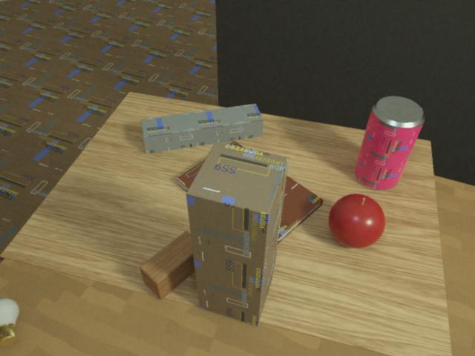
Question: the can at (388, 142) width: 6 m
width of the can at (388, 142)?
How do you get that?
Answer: 6 m can't be right, so I'll go by the picture.
Depth ≈ 55.1 cm
Edges: (364, 135), (411, 150)
Apparent size = sqrt((411 - 364)^2 + (150 - 135)^2) = 49 px
Focal length ≈ 410 px
Physical size = depth * apparent size / focal length = 55.1 * 49 / 410 = 6.6 cm
